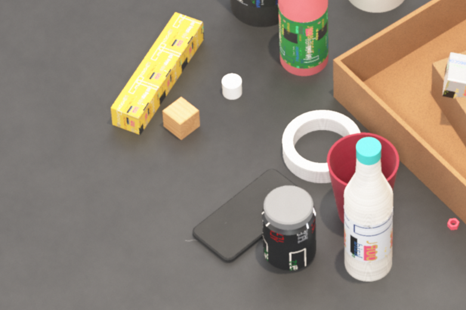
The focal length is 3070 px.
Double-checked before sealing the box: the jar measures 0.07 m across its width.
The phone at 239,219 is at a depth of 4.2 m.
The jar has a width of 0.07 m.
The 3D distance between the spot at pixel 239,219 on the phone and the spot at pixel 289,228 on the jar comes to 0.14 m.
